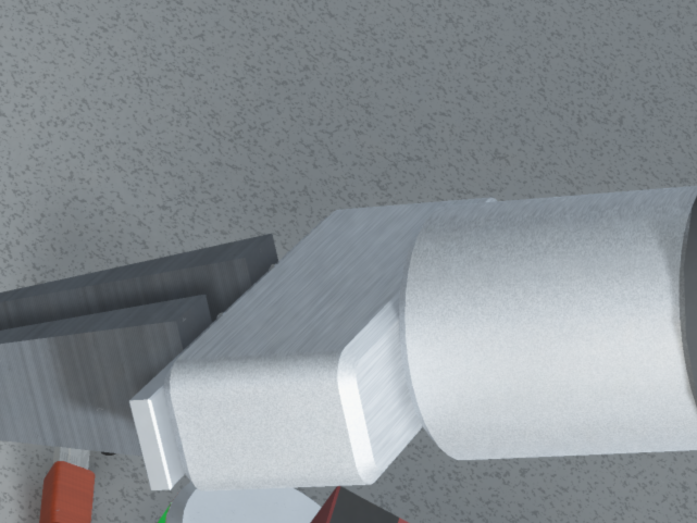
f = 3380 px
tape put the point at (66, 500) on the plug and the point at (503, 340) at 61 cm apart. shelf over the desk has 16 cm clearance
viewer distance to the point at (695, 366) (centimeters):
107.5
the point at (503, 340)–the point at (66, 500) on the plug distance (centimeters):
61
